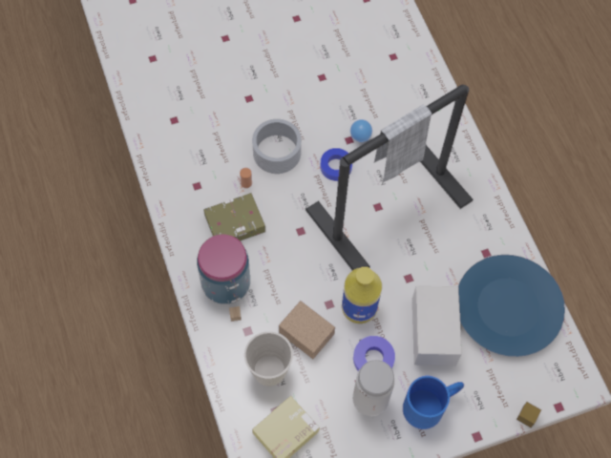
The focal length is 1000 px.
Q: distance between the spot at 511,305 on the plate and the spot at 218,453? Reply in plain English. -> Looks like 1.04 metres.
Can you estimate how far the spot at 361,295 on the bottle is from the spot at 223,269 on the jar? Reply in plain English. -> 0.23 metres or so.
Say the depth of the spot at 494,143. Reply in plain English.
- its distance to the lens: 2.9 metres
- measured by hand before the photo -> The camera is 2.9 metres from the spot at 494,143.
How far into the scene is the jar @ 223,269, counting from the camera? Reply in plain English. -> It's 1.65 metres away.
